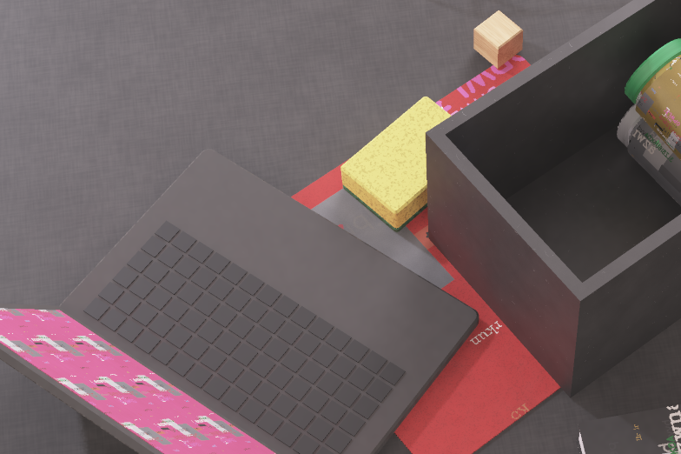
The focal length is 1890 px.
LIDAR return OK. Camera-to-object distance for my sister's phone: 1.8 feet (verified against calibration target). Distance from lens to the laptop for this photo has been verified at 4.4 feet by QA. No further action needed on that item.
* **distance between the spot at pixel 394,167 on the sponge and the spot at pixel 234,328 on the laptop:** 0.6 feet
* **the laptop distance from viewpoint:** 4.4 feet
